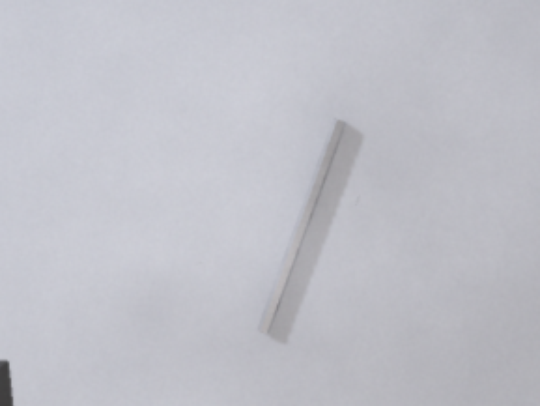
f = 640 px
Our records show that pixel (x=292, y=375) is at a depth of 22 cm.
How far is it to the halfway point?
11 cm
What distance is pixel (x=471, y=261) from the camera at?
approximately 21 cm
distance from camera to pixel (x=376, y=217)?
approximately 20.8 cm
